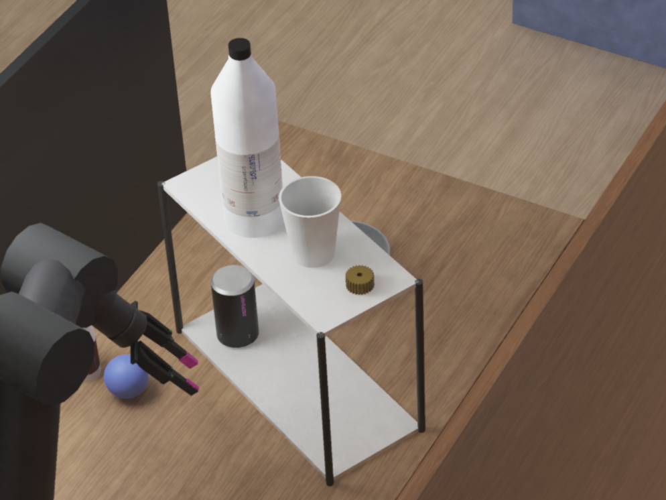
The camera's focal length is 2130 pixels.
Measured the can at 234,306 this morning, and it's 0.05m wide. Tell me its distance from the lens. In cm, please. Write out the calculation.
True size = 5.0 cm (as stated)
Opposite edges: (213, 308), (256, 304)
Apparent size = √((256 - 213)² + (308 - 304)²) = 43 px
Distance = focal length × true size / apparent size = 2130 × 5.0 / 43 = 247.7 cm
